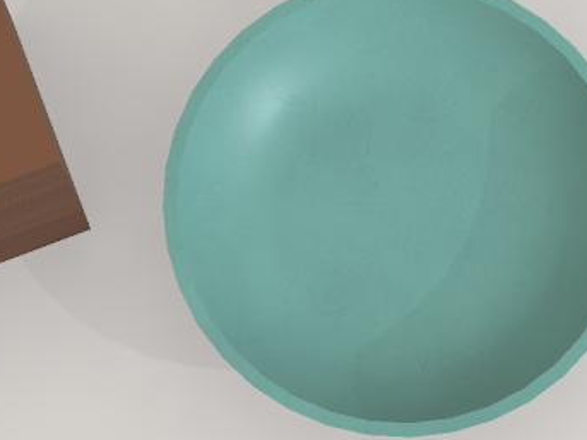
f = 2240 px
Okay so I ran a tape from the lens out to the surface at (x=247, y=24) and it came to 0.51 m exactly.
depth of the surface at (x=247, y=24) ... 0.51 m.
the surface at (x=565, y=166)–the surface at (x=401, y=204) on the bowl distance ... 0.04 m.
